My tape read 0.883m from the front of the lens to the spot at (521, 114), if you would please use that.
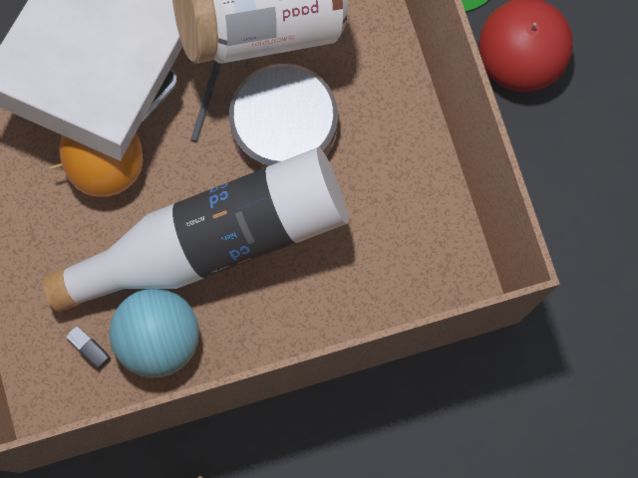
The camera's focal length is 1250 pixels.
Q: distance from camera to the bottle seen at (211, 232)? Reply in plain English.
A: The depth is 0.784m.
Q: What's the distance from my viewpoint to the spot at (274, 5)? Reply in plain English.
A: 0.77m from the camera.
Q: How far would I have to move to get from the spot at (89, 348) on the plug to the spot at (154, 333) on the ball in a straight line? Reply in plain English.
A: 0.068m
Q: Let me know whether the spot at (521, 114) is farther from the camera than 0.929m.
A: No
